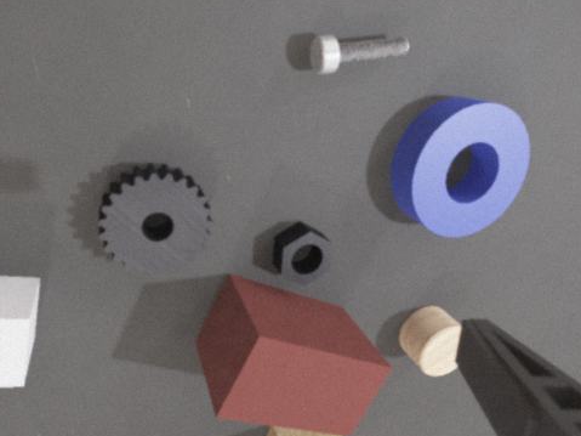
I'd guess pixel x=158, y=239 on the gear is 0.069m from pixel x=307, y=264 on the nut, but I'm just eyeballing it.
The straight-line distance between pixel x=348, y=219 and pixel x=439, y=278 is 0.08m.
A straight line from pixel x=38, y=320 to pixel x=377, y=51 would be 0.19m long.
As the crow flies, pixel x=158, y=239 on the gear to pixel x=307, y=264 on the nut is 0.079m.
